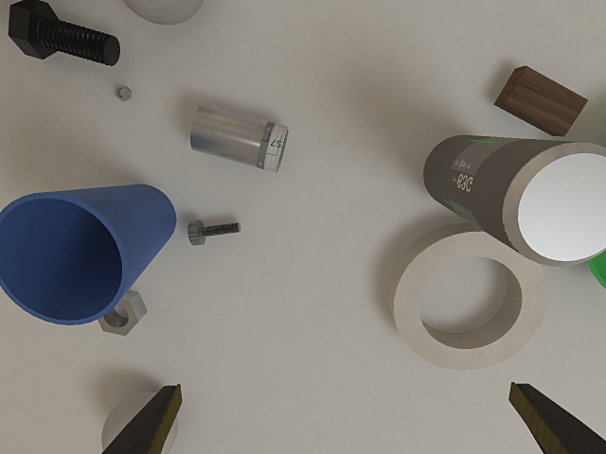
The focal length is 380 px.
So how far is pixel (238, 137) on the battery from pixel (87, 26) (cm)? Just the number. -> 13.7
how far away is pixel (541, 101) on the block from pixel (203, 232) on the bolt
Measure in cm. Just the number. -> 25.3
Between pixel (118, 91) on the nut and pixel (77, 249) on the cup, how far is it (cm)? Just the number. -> 11.6
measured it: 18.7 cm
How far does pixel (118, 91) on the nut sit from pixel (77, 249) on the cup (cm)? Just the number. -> 18.7
